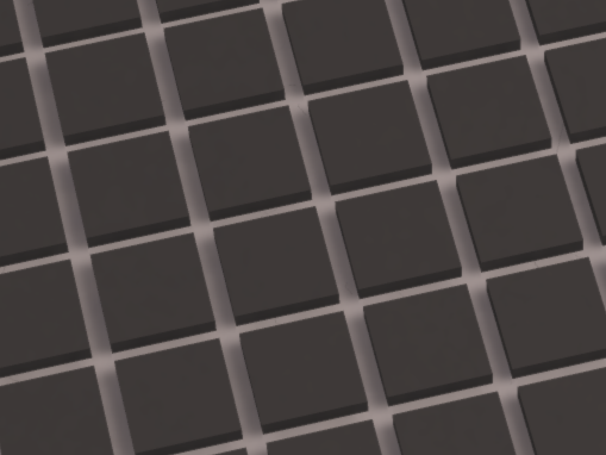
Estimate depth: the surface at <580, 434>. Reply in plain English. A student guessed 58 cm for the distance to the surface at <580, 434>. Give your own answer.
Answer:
The camera is 50.3 cm from the surface at <580, 434>.
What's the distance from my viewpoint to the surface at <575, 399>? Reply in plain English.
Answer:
Somewhere near 50.6 cm.
